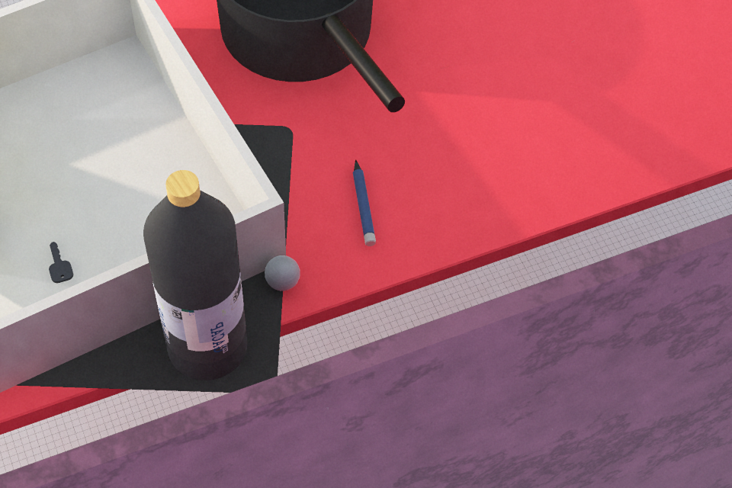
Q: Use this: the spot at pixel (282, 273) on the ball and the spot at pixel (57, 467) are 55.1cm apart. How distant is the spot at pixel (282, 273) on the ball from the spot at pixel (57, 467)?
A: It comes to 55.1cm.
